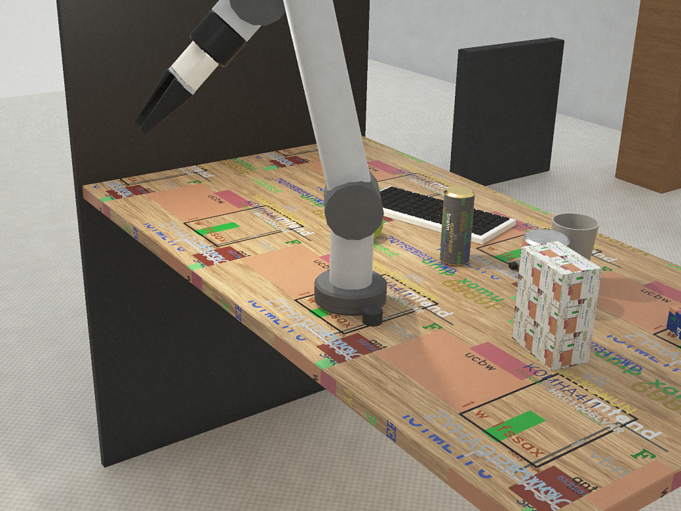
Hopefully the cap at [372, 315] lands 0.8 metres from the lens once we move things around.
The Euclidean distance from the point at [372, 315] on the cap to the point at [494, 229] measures 0.4 metres.
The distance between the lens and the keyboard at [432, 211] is 1.8 metres.
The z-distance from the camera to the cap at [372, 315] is 1.4 metres.
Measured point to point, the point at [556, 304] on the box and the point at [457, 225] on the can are 0.4 metres apart.
